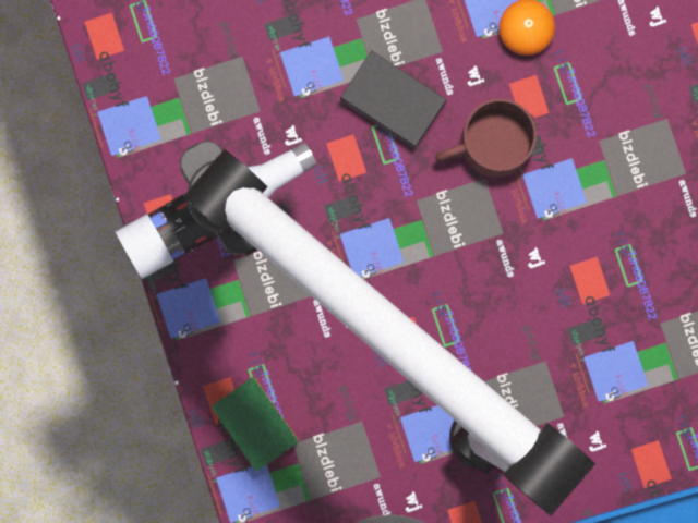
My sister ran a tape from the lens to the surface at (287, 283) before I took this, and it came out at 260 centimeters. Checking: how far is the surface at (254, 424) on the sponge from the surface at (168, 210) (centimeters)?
29
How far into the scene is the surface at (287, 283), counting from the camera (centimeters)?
260
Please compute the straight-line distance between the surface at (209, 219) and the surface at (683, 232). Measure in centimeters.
67
